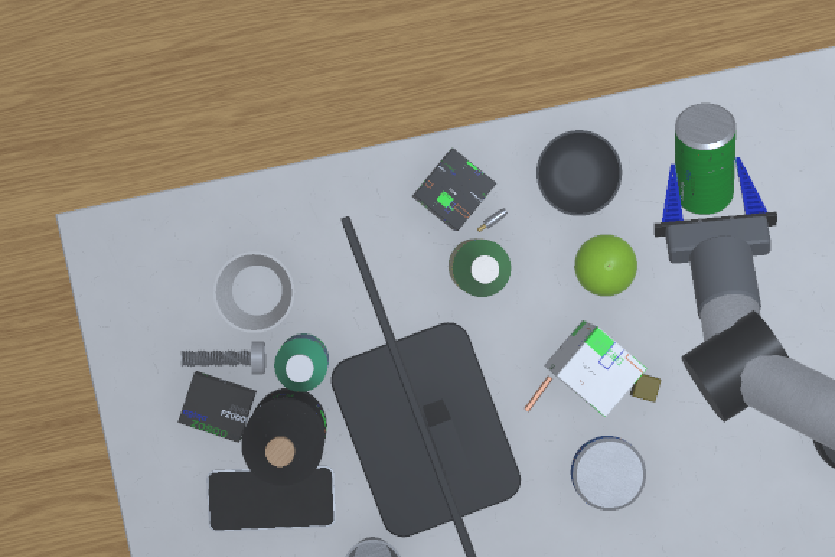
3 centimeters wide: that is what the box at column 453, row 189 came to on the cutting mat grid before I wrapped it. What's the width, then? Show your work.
Real size ≈ 3.0 cm (from the question)
No estimate is needed, so the answer is 3.0 cm.
